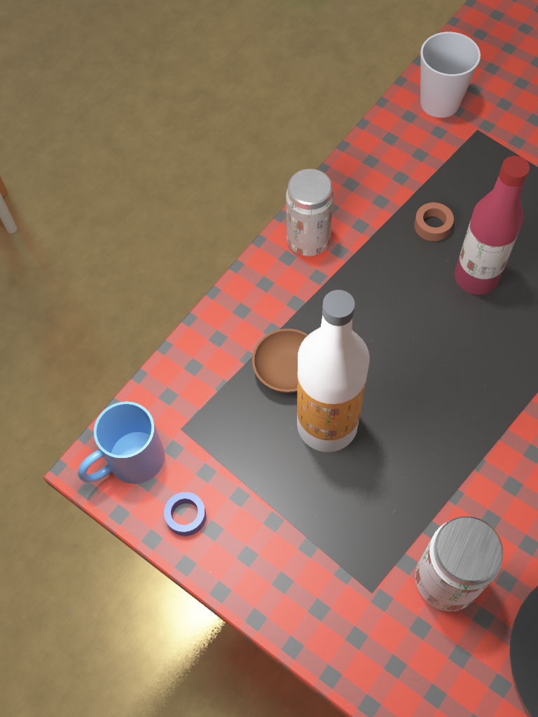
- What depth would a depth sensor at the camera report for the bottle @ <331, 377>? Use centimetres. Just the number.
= 90.1
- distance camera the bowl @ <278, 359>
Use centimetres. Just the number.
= 113.2
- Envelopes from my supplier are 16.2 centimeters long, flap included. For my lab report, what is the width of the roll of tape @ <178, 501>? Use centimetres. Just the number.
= 4.7
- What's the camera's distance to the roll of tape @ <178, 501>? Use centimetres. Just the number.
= 104.3
